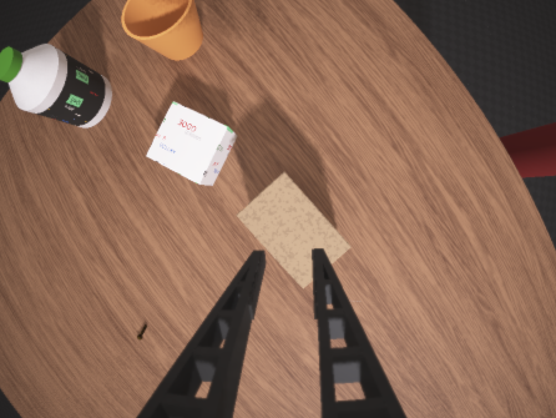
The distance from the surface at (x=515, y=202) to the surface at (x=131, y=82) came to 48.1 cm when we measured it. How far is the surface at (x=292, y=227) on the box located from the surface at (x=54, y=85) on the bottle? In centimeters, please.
25.7 cm.
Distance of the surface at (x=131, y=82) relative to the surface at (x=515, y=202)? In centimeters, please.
48.1 cm.
